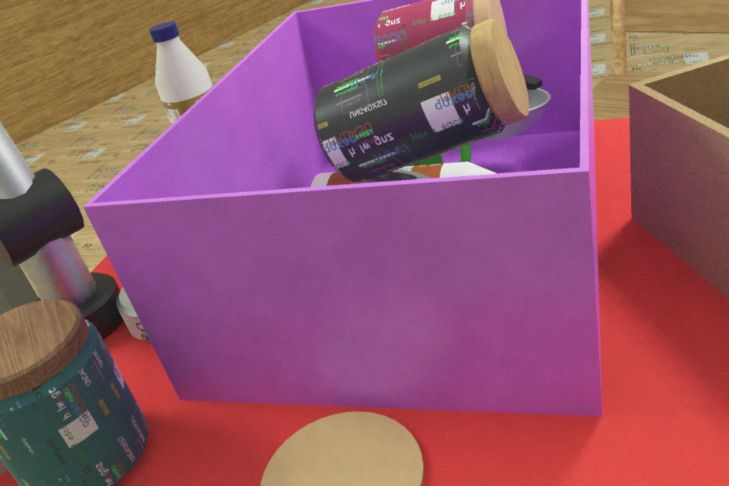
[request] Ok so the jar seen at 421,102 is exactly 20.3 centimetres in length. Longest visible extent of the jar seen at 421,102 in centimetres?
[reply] 20.3 cm
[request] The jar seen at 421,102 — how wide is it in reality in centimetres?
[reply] about 10.1 cm
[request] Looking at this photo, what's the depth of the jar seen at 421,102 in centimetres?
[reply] about 62.4 cm
